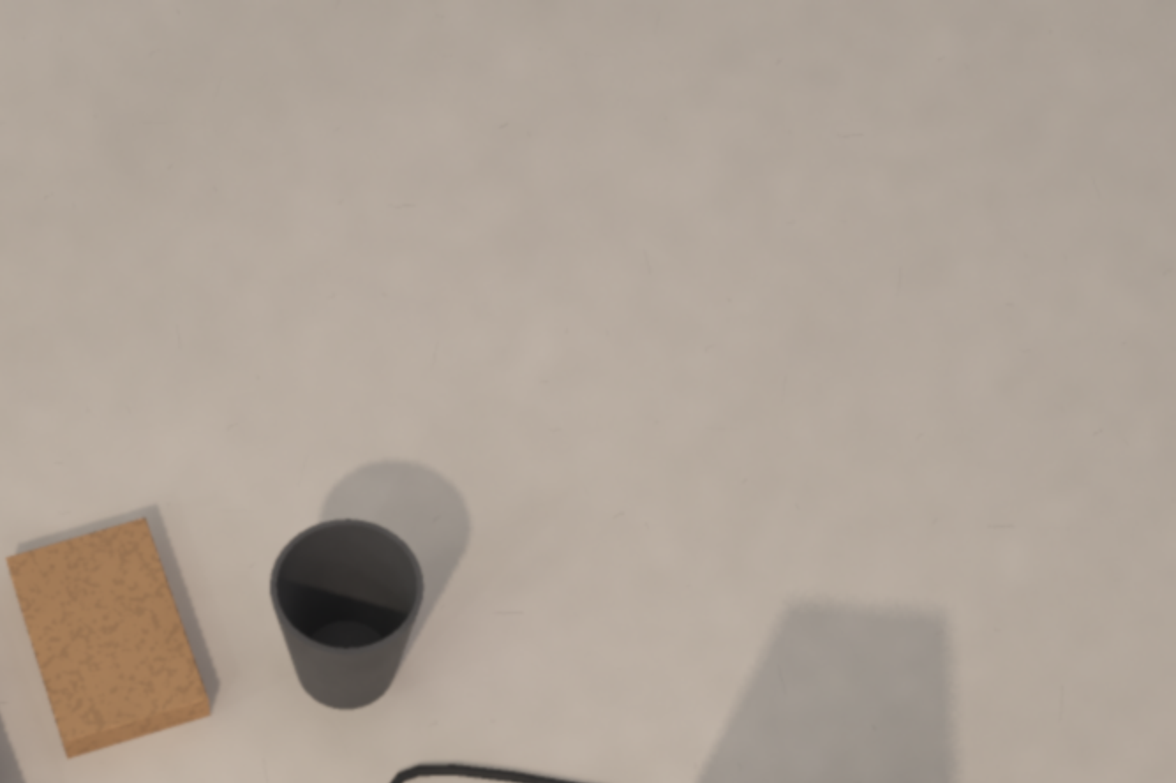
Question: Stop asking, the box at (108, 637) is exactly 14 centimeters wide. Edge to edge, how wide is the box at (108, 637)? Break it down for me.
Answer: True size = 14.0 cm (your figure)
No estimate is needed, so the answer is 14.0 cm.
